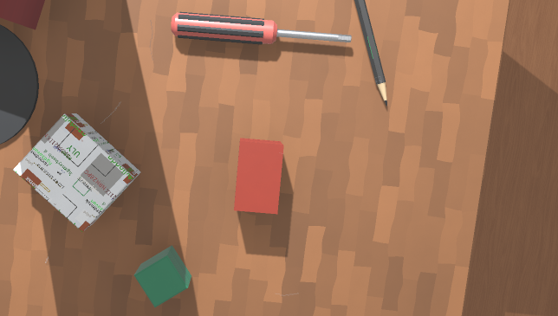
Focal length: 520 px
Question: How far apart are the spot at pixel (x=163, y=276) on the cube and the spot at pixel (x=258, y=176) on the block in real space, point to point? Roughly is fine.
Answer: 4in.

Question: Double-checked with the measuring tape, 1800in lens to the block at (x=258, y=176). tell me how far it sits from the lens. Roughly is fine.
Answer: That 1800in doesn't fit this picture. I'd estimate 15in.

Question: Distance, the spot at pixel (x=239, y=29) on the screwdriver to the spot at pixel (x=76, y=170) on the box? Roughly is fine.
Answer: 6in.

